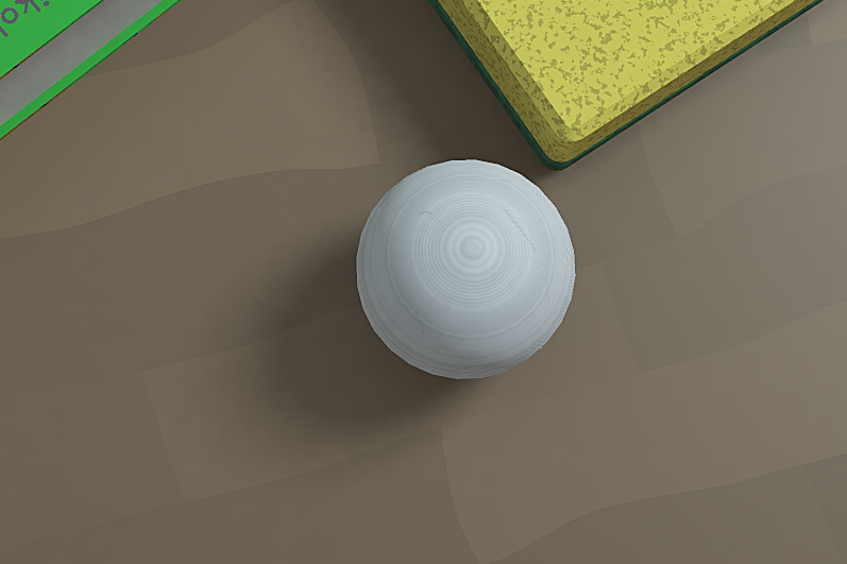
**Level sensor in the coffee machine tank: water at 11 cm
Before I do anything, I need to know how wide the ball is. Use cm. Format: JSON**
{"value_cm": 3.8}

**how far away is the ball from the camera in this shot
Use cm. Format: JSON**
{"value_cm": 25.4}

